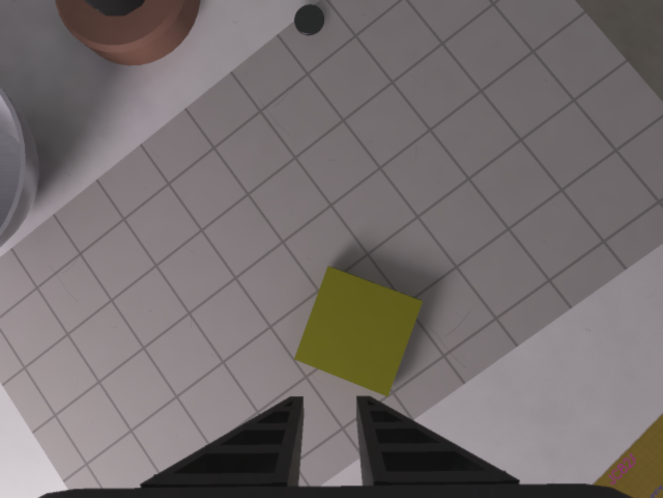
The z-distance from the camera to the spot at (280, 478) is 9.2 centimeters.
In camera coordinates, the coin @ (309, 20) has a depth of 25.9 centimeters.
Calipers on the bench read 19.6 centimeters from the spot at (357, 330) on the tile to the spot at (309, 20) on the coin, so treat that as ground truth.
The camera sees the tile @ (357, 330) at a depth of 24.3 centimeters.
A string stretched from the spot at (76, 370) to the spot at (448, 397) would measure 24 centimeters.
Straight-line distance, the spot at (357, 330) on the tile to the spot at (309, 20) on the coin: 19.6 centimeters.
